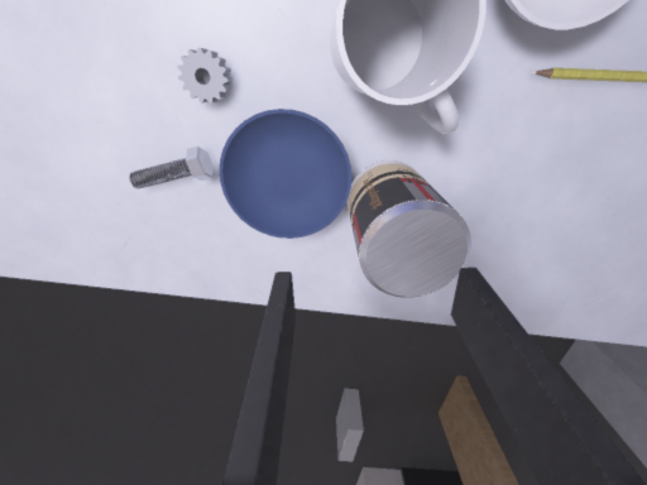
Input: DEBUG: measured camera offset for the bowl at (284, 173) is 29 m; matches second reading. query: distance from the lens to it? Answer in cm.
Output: 29 m can't be right. It looks like about 28.8 centimetres.
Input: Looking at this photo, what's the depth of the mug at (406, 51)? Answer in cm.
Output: 24.4 centimetres
